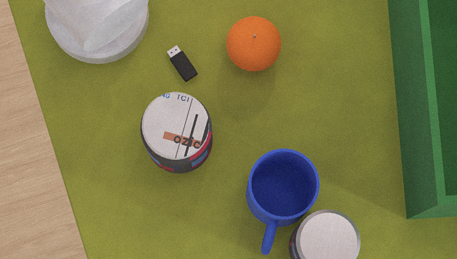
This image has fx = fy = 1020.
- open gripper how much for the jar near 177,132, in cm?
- Close to 7.6 centimeters.
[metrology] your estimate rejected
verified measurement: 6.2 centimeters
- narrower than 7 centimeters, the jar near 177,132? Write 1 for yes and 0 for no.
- 1
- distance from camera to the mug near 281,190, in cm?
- It's 94.8 centimeters away.
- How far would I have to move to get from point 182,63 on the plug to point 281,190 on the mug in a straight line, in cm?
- Straight line: 15.2 centimeters.
